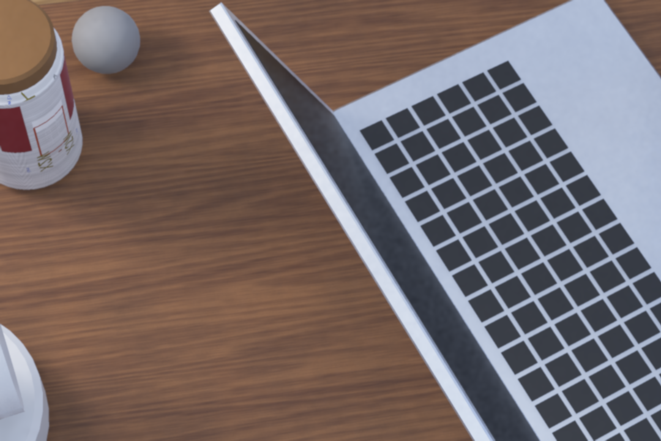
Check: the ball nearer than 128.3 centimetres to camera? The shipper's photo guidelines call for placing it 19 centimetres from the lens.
yep

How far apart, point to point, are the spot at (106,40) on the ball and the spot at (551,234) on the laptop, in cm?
about 30.2 centimetres

